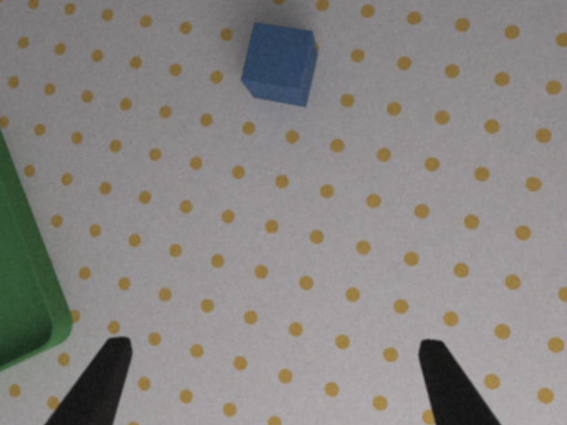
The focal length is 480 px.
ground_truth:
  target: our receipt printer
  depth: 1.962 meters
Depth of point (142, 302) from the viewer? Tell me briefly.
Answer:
The range from the camera to point (142, 302) is 0.349 meters.
